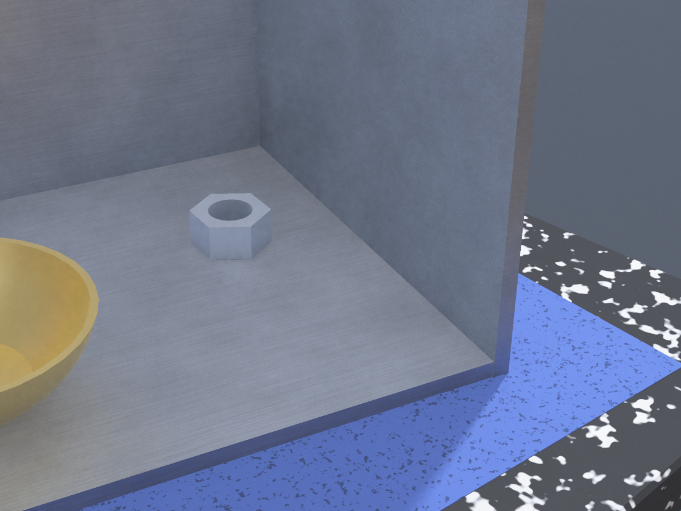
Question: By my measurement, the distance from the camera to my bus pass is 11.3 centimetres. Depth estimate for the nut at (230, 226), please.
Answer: Roughly 56.2 centimetres from the viewpoint.

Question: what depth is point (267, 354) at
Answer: It's 50.7 centimetres away.

